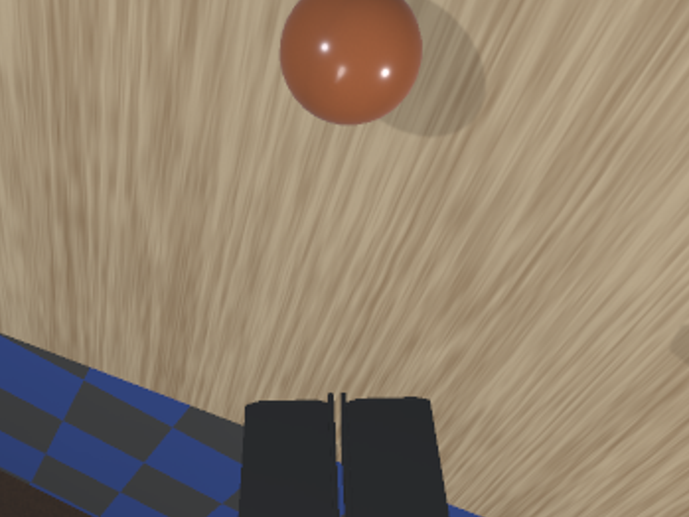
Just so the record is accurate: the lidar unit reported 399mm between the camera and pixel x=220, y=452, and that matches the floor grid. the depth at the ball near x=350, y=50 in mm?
approx. 172mm
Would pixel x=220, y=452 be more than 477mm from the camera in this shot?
nope
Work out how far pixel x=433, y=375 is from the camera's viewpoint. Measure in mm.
approx. 307mm
